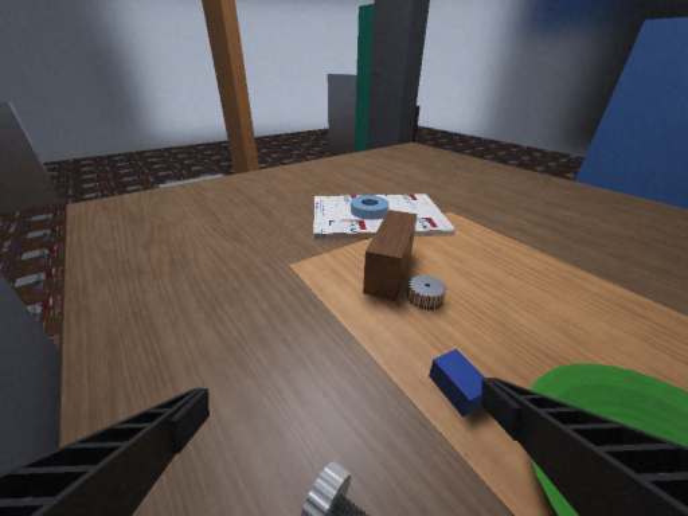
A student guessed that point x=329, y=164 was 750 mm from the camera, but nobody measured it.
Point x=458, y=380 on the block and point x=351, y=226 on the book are 320 mm apart.
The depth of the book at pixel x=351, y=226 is 519 mm.
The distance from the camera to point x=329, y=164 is 877 mm.
